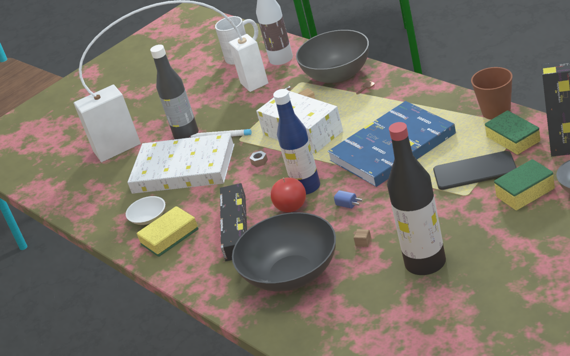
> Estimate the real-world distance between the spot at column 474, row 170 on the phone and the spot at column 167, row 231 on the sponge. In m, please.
0.62 metres
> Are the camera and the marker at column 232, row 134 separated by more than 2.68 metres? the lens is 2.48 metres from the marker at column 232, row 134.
Nope
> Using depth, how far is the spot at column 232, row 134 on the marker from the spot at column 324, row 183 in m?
0.31 metres
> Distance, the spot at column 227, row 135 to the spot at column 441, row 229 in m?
0.59 metres
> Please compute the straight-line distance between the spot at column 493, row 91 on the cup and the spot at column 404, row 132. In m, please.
0.49 metres
